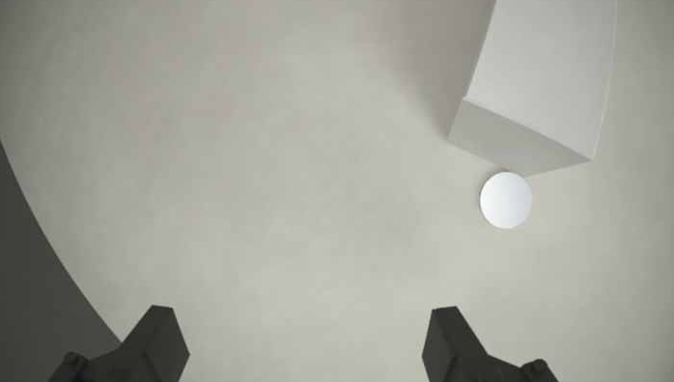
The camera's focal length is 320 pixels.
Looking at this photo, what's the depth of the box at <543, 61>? 6.7 centimetres
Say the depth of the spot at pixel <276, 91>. 16 centimetres
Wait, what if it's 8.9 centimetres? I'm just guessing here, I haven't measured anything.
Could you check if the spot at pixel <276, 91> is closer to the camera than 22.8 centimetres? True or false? true
